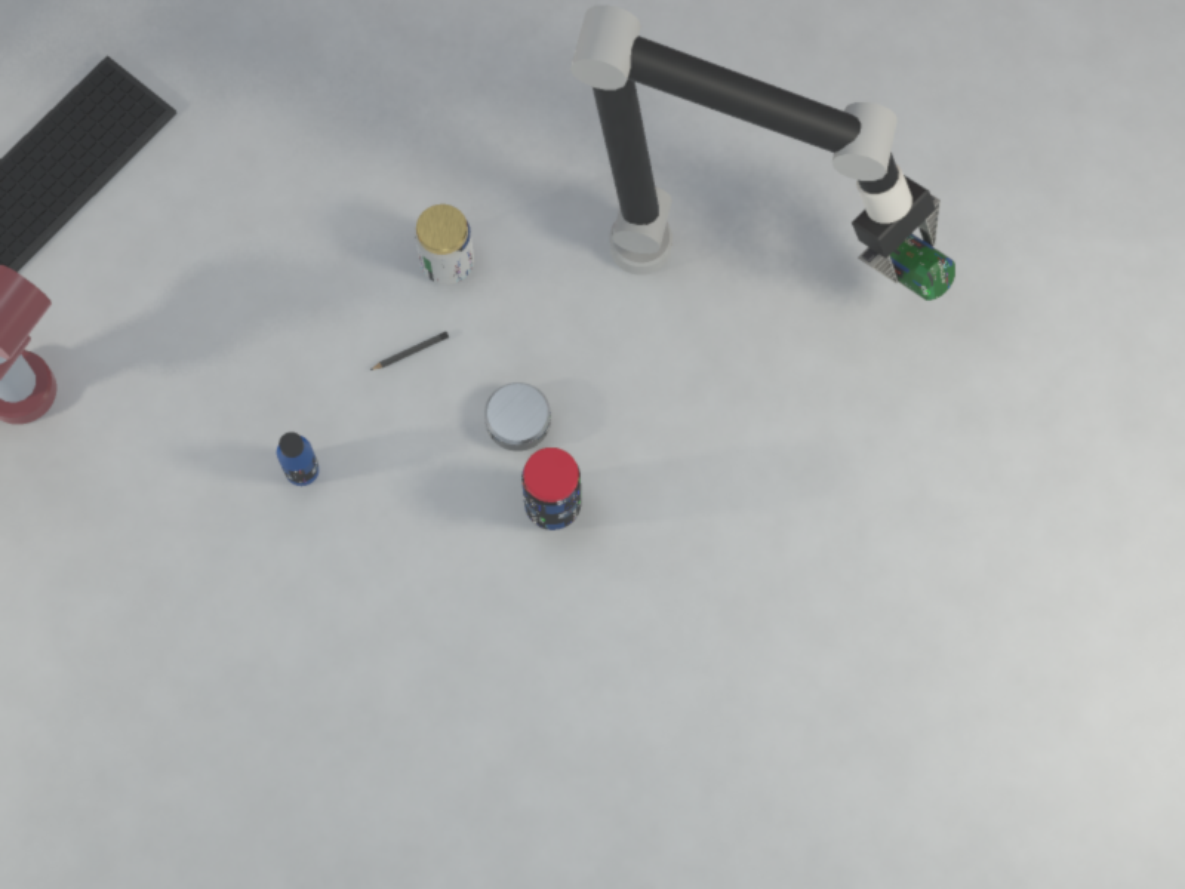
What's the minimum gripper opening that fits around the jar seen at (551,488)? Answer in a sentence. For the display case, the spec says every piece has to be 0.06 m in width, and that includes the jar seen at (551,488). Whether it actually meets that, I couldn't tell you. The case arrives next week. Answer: The width across the jar seen at (551,488) works out to 0.07 m.
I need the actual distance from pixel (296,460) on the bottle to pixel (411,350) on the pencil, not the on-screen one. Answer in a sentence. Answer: Going straight from pixel (296,460) on the bottle to pixel (411,350) on the pencil covers 0.23 m.
